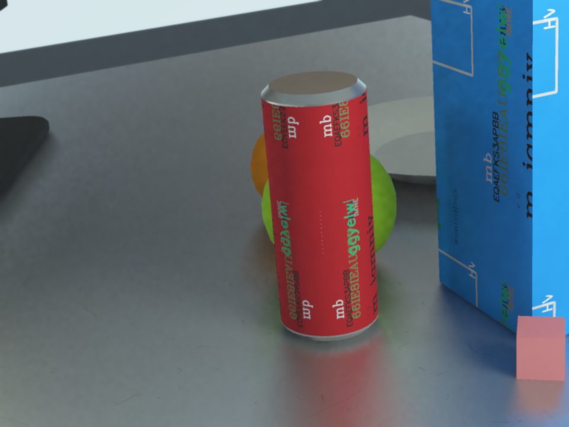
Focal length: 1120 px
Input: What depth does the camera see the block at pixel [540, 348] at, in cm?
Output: 52.7 cm
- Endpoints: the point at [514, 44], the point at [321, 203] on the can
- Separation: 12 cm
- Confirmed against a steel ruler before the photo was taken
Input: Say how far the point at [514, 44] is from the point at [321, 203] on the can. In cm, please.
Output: 12 cm
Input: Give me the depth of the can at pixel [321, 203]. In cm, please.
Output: 55.2 cm
